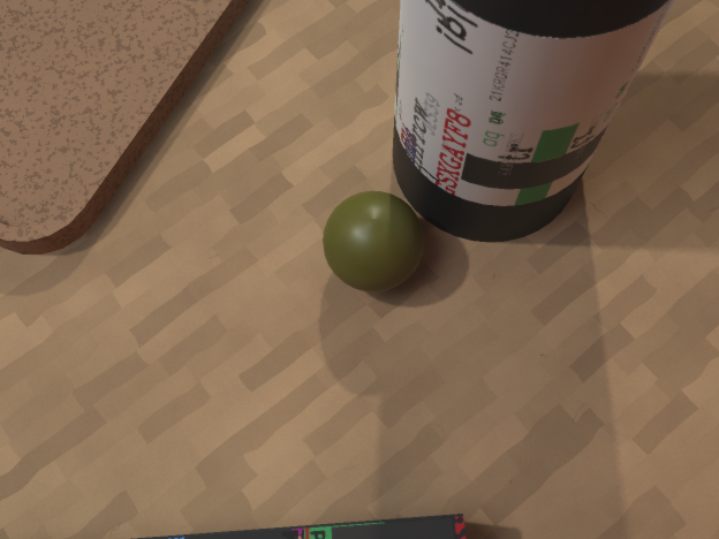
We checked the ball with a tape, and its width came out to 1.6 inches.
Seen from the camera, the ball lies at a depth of 13.3 inches.
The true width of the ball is 1.6 inches.
